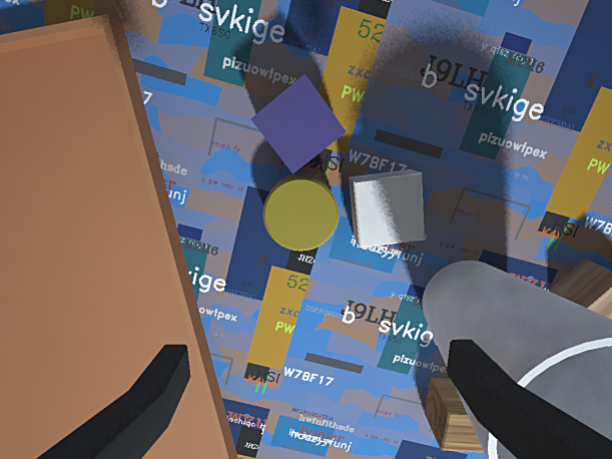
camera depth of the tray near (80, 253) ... 21.3 centimeters.
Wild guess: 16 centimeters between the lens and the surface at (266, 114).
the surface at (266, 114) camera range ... 16.5 centimeters.
